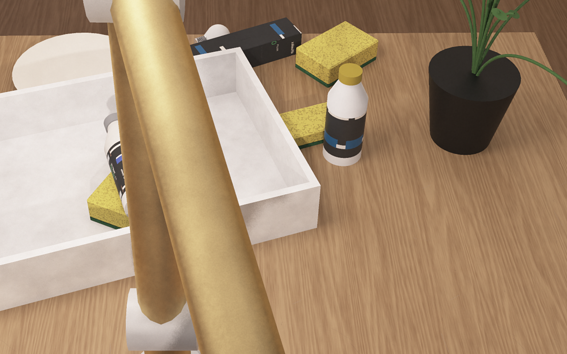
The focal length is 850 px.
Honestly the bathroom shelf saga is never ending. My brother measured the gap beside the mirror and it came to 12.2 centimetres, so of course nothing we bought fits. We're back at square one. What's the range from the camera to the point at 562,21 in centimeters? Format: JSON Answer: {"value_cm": 257}
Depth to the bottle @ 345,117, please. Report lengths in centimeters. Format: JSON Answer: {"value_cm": 109.9}
